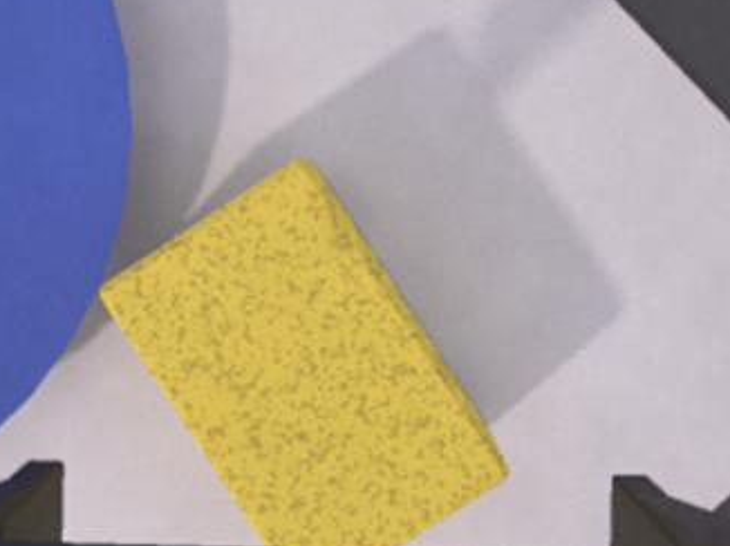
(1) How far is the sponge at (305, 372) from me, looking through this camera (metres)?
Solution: Approx. 0.195m
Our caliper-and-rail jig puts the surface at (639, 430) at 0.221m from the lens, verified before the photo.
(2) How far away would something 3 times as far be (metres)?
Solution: 0.663m
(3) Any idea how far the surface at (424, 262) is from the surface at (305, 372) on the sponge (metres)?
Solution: Approx. 0.05m
